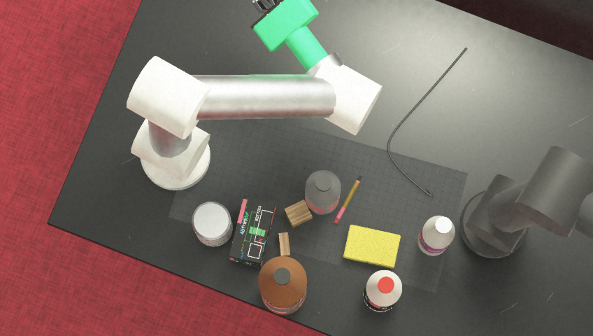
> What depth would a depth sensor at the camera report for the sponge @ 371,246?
Roughly 3.12 m from the viewpoint.
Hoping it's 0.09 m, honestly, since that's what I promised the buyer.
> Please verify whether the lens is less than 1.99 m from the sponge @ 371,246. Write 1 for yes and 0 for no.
0
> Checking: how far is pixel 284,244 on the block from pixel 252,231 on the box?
Roughly 0.08 m in a straight line.
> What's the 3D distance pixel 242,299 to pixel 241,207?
Roughly 0.19 m.
